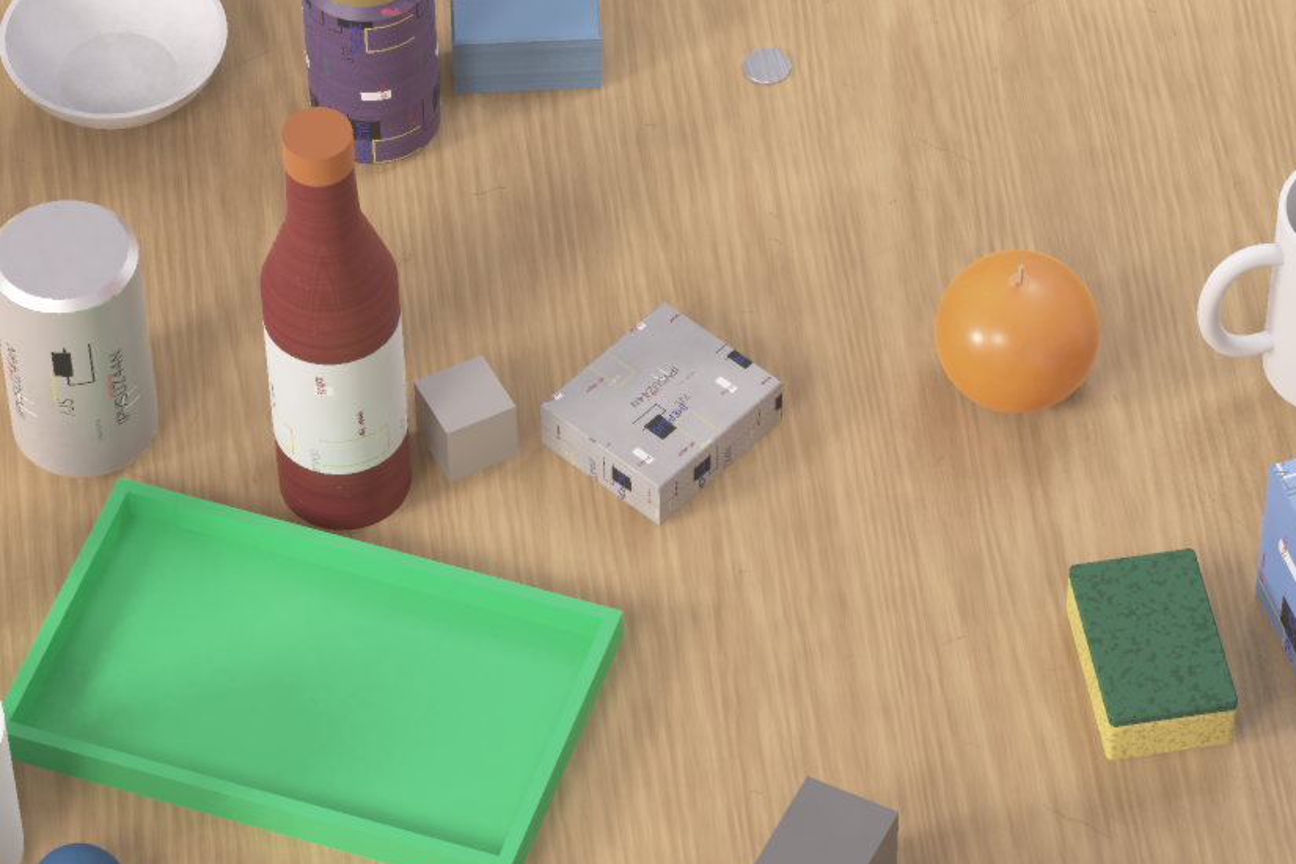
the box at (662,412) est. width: 9 centimeters
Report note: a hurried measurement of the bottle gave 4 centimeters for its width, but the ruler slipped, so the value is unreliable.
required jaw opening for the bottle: 6 centimeters
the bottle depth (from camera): 253 centimeters
